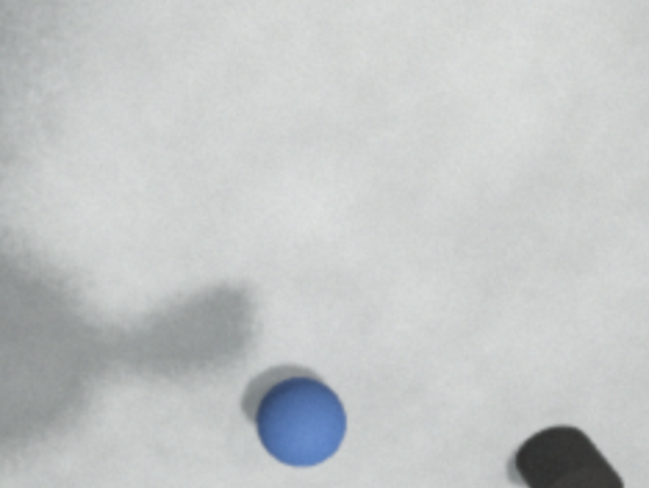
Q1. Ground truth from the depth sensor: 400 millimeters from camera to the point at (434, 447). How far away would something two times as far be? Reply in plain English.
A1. Going by the figure you gave, it's 800 millimeters.

